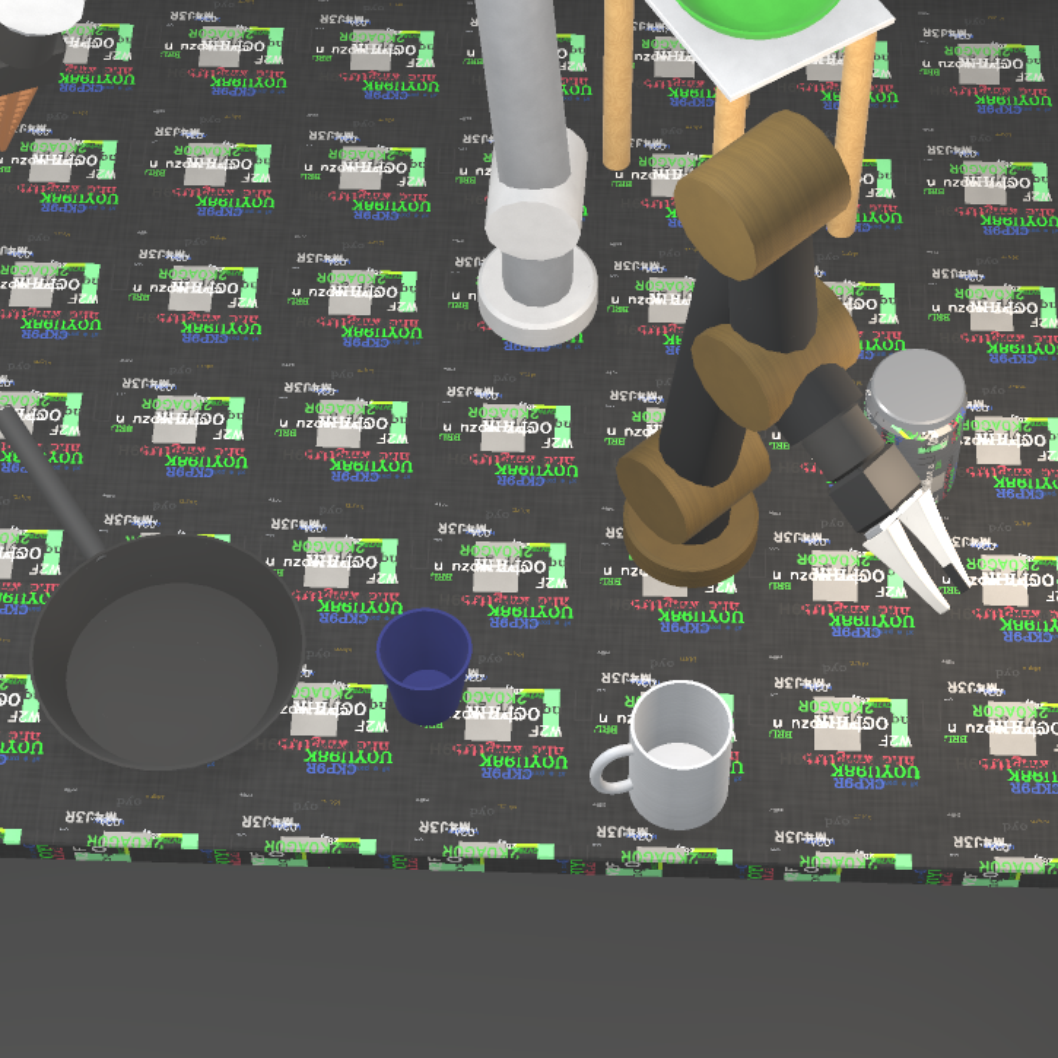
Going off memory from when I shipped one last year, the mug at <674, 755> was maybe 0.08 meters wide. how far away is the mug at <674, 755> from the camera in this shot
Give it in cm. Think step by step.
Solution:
True size ≈ 9.9 cm
Edges: (631, 725), (727, 783)
Size in the image = √((727 − 631)² + (783 − 725)²) = 112 px
Focal length ≈ 3390 px
Depth = focal length × true size ÷ size in the image = 3390 × 9.9 ÷ 112 = 299.7 cm
